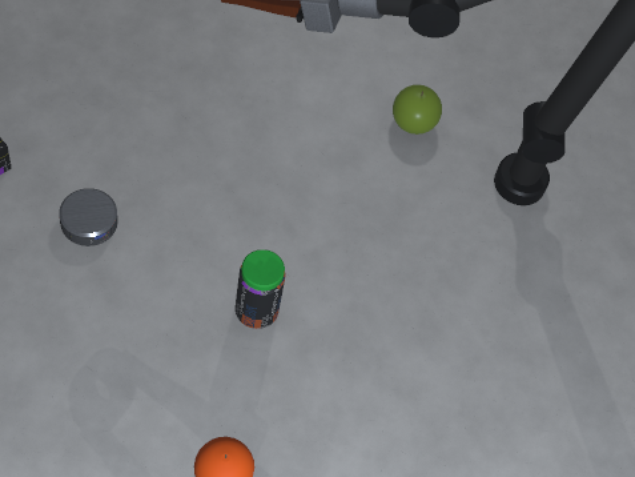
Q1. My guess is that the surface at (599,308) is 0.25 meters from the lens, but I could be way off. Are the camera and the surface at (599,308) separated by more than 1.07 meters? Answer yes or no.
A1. Yes

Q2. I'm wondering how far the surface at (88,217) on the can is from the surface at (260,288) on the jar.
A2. About 0.31 meters.

